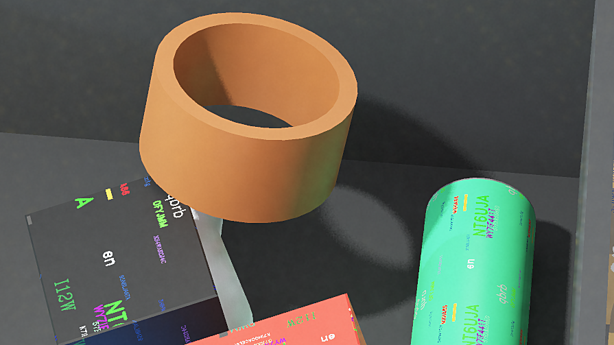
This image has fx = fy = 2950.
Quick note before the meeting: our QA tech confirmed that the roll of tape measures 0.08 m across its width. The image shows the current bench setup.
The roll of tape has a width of 0.08 m.
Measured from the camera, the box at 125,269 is 1.15 m away.
